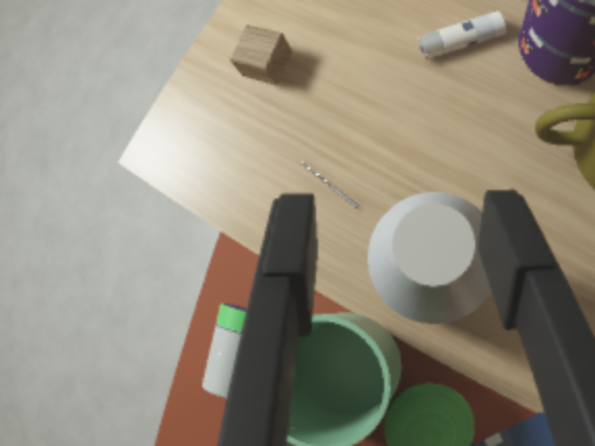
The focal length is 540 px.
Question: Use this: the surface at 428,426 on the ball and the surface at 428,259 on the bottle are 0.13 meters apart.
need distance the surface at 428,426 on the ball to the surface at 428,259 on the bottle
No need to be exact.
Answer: 0.13 meters, as you mentioned.

